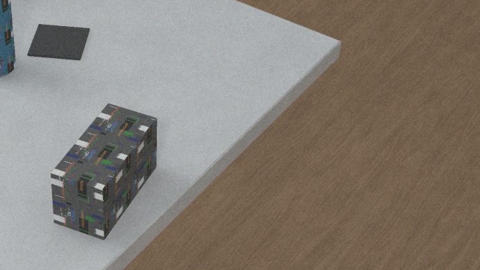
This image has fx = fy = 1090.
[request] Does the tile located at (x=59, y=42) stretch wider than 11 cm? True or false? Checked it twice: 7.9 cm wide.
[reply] False
